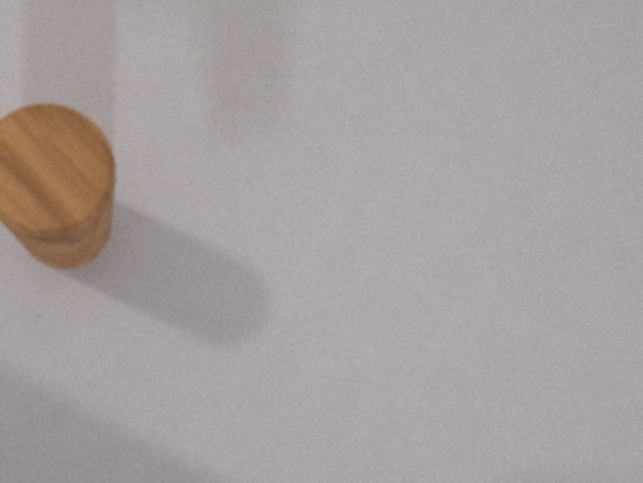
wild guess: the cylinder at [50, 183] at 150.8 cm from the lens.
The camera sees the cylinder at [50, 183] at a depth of 12.6 cm.
